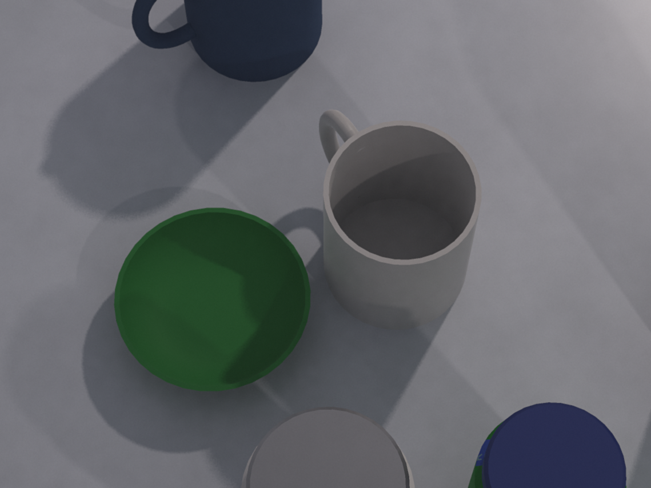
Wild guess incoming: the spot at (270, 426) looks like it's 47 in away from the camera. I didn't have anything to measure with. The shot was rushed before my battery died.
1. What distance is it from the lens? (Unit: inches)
about 37.8 in
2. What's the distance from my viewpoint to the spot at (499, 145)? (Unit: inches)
about 40.5 in
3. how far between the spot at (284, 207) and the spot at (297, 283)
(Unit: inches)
about 2.4 in
